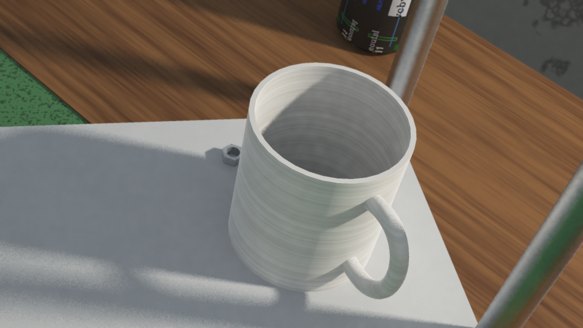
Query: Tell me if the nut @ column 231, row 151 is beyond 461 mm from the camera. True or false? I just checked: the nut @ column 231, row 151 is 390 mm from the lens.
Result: False.
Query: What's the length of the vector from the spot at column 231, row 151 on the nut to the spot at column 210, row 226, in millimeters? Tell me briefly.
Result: I get 46 mm.
